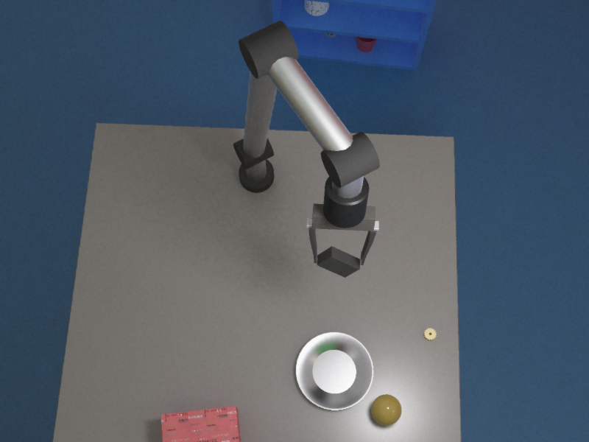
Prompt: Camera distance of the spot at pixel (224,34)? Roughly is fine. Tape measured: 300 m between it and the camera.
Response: That 300 m doesn't fit this picture. I'd estimate 298 cm.

